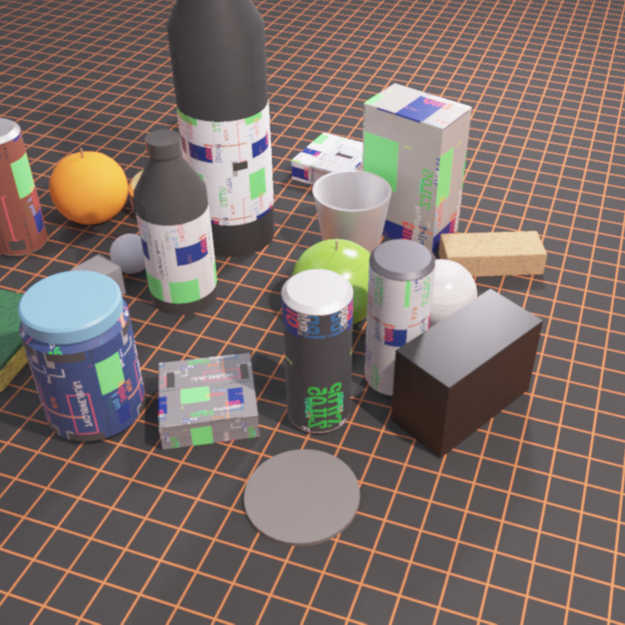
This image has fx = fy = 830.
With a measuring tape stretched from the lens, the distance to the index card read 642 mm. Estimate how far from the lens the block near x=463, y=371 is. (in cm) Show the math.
Actual span ≈ 14.5 cm
Endpoints: (394, 423), (532, 314)
Span in pixels = √((532 - 394)² + (423 - 314)²) = 176 px
Depth = focal length · actual span / span in pixels = 830 · 14.5 / 176 = 68.4 cm
